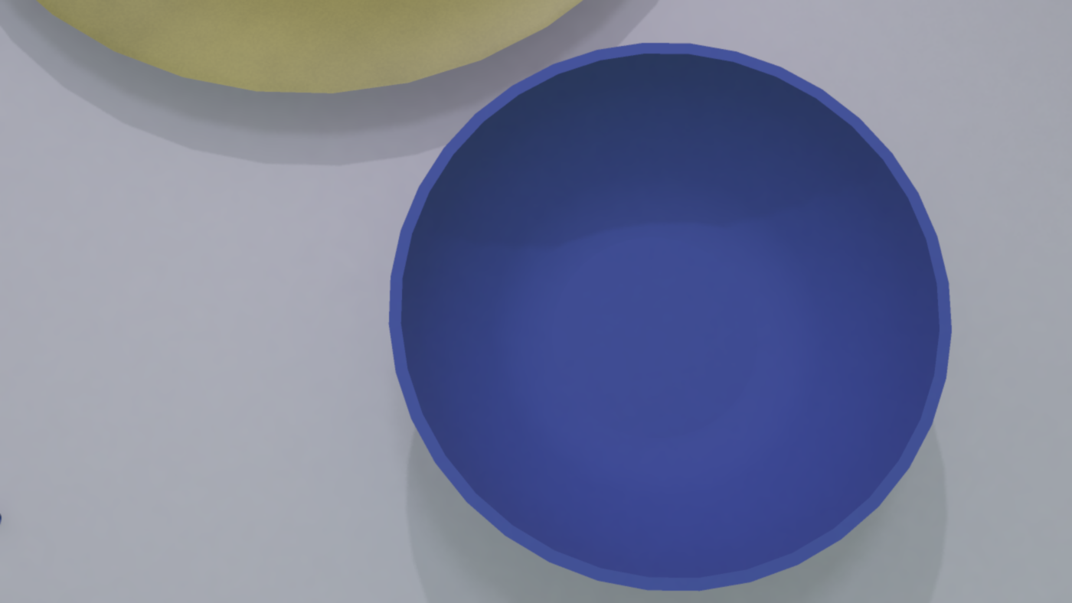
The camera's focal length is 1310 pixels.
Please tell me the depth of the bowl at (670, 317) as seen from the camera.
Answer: ~36 cm.
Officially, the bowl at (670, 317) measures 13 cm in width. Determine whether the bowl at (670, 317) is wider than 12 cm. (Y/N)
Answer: Y.
